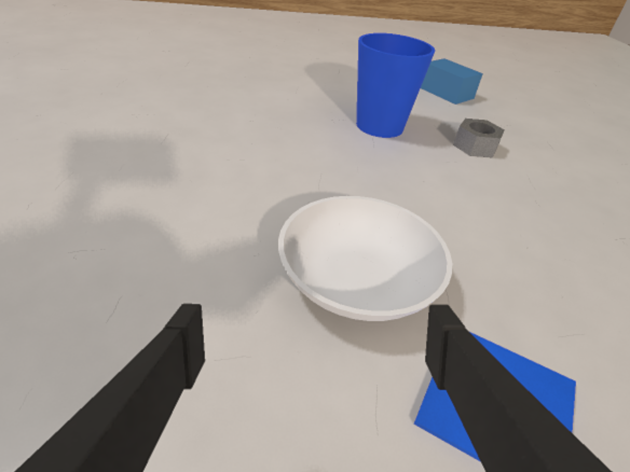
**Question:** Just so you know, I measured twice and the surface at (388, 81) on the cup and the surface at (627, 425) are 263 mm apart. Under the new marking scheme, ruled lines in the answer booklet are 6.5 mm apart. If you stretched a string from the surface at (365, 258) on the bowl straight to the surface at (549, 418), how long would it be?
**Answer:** 173 mm

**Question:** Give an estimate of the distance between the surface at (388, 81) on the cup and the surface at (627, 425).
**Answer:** 263 mm

